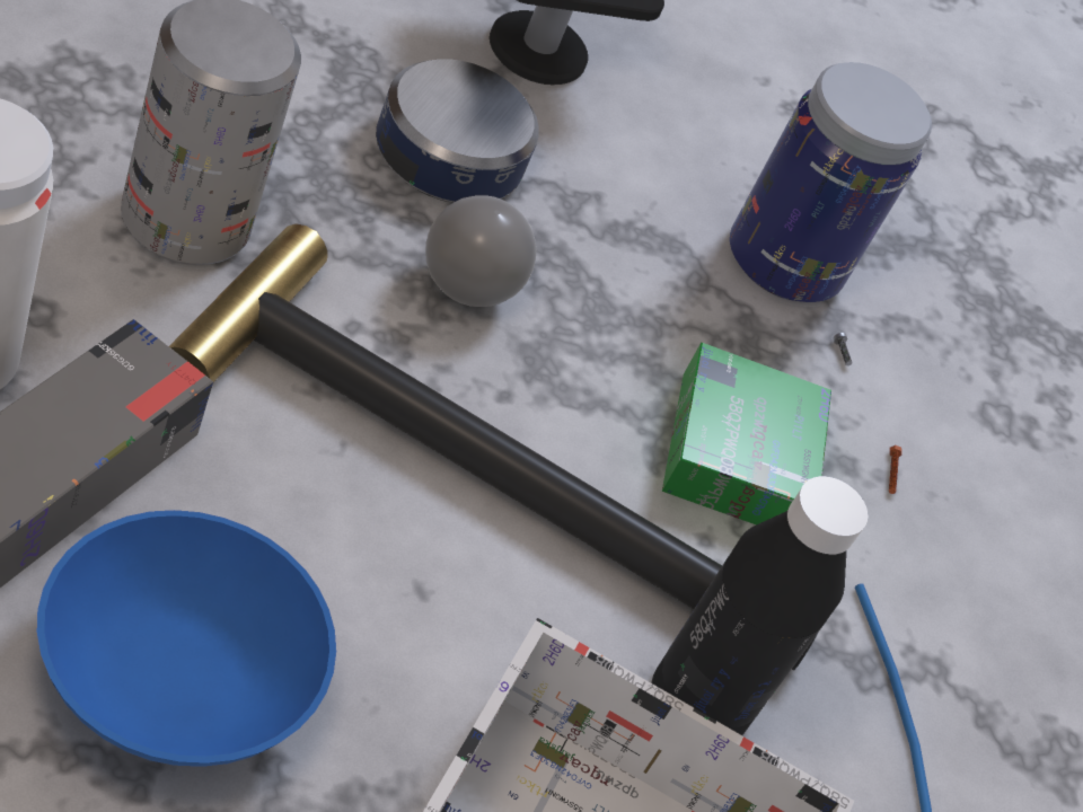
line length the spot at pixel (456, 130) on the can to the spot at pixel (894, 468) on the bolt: 29 cm.
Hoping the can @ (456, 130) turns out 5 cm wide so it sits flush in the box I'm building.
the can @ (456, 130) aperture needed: 8 cm.
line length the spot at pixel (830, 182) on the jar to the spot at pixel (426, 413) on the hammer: 26 cm.
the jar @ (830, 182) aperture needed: 7 cm.
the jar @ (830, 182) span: 13 cm.
